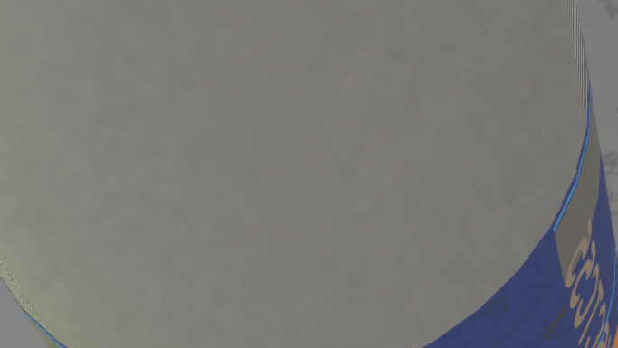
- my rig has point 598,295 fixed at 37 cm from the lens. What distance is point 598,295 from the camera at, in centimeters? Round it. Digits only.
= 37
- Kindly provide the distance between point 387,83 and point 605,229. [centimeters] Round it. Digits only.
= 10
